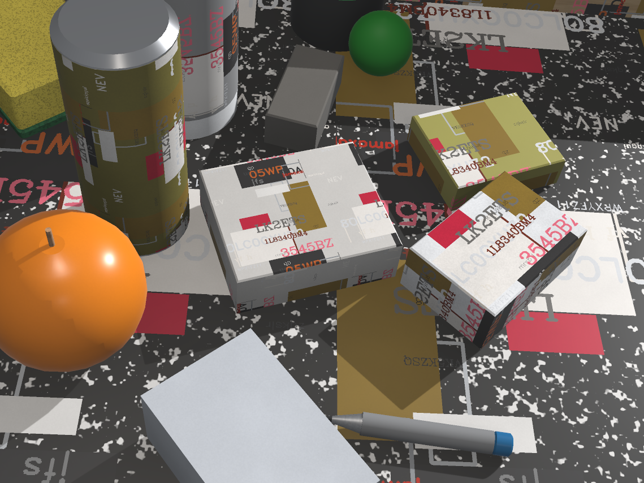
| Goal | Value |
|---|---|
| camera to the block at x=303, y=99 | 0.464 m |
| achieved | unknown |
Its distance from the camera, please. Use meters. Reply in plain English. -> I'd say 0.509 m.
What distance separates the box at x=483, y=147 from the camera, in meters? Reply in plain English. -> The box at x=483, y=147 sits about 0.502 m away.
